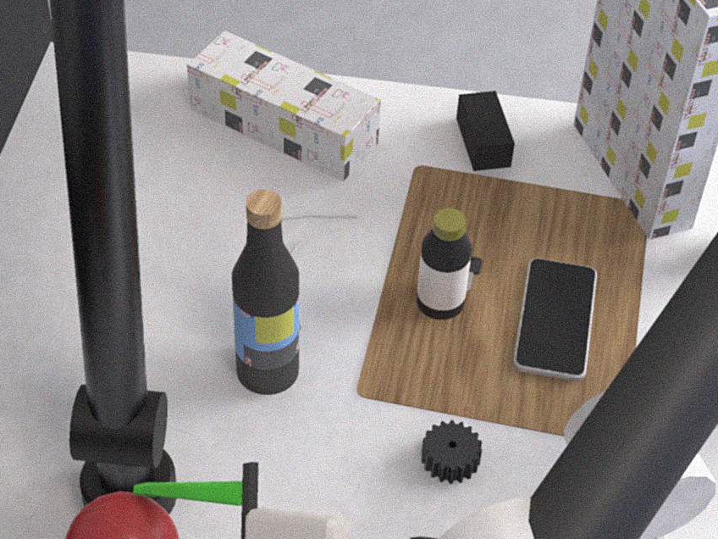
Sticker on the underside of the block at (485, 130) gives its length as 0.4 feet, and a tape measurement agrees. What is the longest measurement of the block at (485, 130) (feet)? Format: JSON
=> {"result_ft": 0.4}
